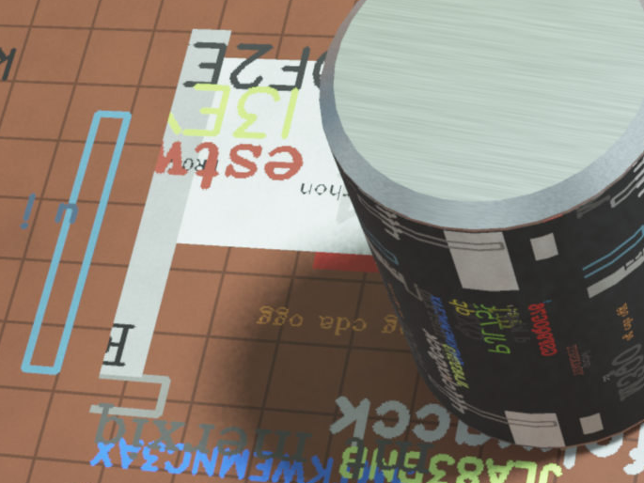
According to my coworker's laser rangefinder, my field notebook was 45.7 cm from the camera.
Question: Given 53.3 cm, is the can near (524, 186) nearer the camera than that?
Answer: Yes

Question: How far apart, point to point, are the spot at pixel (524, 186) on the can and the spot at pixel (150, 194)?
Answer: 17.7 cm

